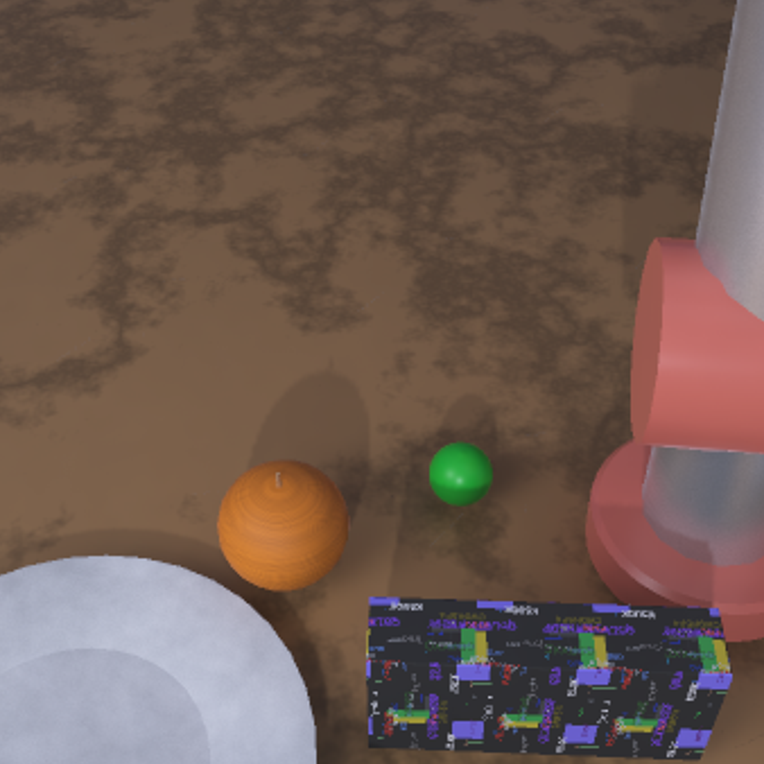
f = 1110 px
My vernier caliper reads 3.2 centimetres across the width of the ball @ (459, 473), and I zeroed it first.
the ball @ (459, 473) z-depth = 58.2 centimetres
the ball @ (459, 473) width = 3.2 centimetres
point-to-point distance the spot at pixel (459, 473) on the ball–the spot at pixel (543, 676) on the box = 14.7 centimetres
